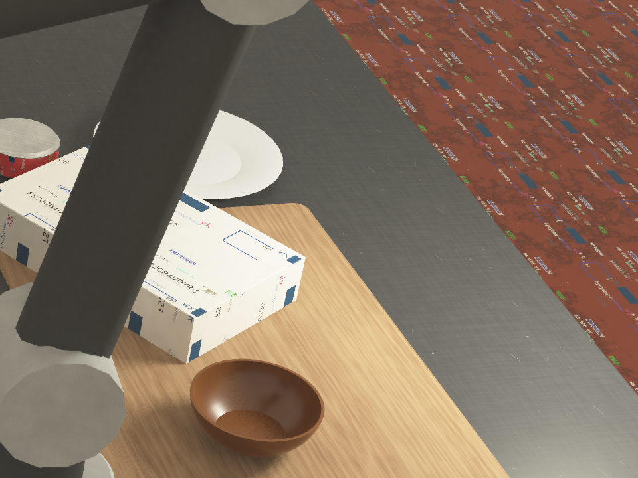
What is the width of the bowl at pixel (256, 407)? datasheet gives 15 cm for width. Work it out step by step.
True size = 15.0 cm (as stated)
There's nothing to calculate: the width is 15.0 cm.
